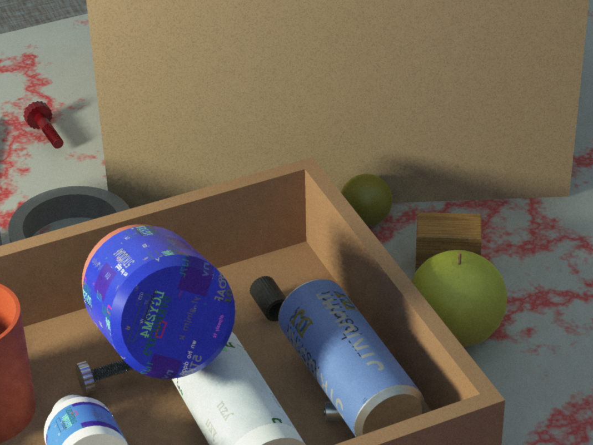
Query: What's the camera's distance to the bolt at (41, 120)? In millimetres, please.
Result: Maybe 1453 millimetres.
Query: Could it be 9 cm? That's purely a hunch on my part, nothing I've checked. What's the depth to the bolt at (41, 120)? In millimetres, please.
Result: Estimated at 1453 millimetres.
